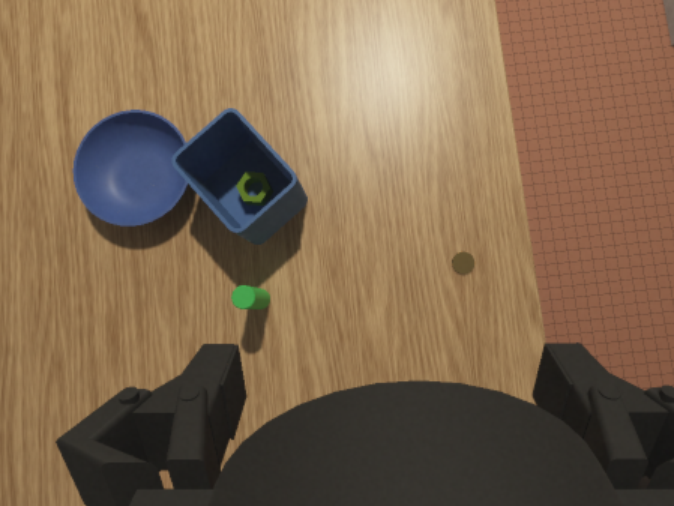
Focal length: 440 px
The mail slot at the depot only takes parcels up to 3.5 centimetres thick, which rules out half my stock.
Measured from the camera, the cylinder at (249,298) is 41 centimetres away.
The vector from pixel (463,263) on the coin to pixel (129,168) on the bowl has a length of 38.4 centimetres.
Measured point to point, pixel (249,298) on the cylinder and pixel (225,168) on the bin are 16.6 centimetres apart.
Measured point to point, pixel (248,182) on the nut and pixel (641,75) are 156.1 centimetres apart.
